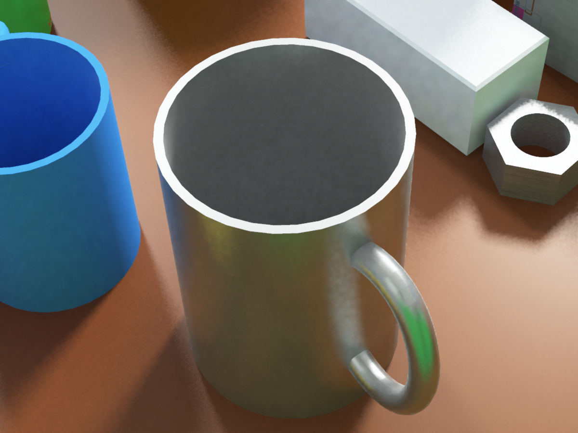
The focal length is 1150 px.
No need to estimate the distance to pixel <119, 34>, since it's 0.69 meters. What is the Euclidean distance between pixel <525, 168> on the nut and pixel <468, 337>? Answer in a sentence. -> I get 0.094 meters.
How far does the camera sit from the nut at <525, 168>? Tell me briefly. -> 0.585 meters.
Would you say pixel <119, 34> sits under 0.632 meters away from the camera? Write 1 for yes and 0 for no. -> 0
